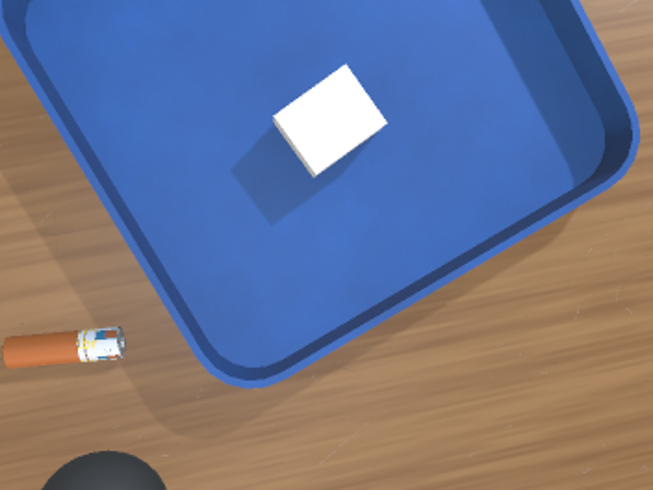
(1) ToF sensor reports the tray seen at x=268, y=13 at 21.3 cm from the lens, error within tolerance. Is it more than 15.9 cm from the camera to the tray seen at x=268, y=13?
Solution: yep
